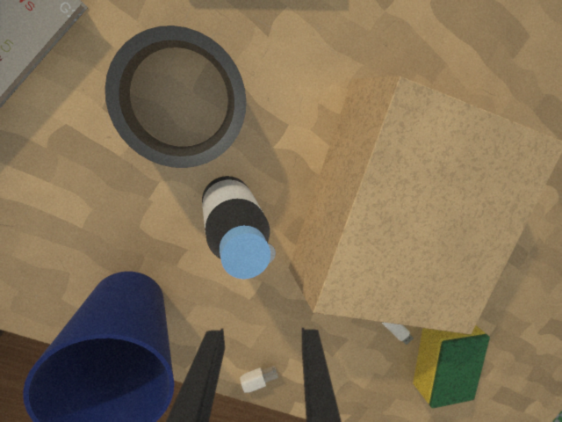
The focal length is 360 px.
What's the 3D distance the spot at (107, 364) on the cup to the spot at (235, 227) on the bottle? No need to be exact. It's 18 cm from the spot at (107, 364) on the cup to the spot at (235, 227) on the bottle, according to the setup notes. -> 18 cm.
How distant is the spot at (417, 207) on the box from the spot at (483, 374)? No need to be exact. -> About 34 cm.
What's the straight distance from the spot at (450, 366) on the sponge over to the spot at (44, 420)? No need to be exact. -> About 38 cm.
